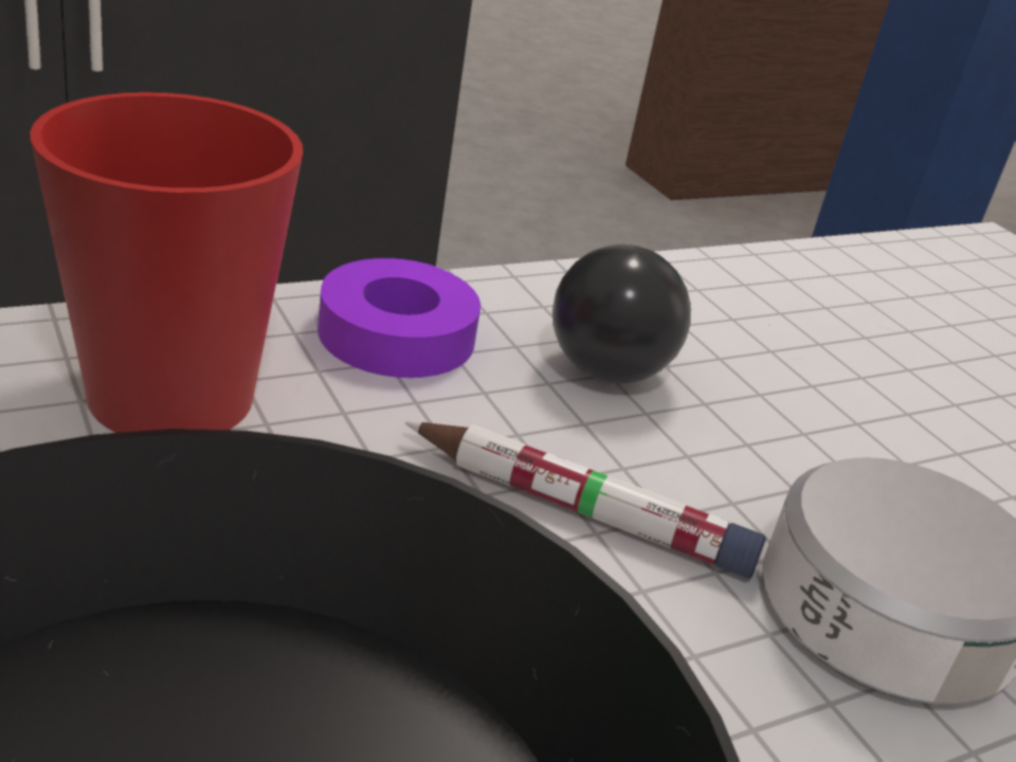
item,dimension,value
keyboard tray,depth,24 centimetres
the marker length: 13 centimetres
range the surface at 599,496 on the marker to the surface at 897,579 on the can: 10 centimetres
